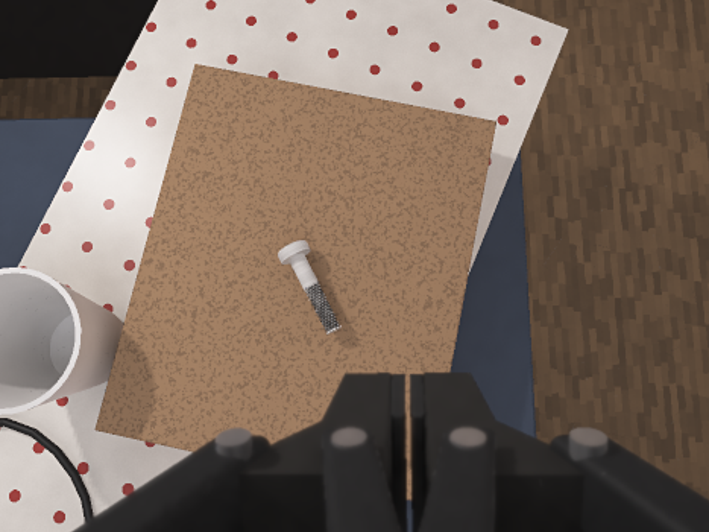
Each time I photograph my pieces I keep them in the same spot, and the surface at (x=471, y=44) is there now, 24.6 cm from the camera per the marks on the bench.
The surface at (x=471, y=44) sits 24.6 cm from the camera.
